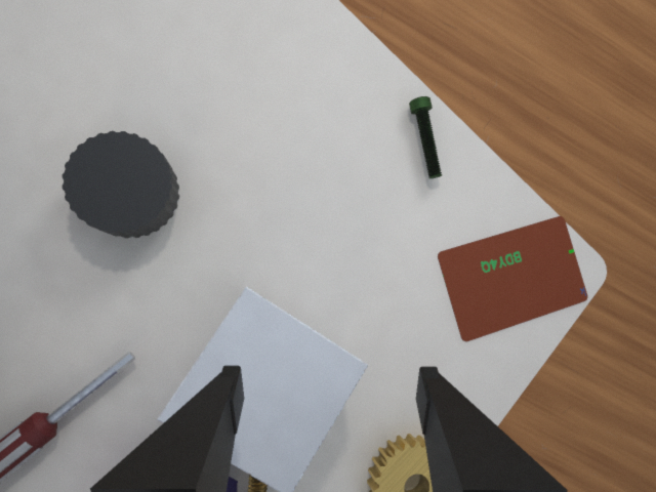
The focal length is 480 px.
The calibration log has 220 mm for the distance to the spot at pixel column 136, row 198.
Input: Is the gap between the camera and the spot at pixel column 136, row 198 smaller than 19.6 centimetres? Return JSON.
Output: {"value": false}
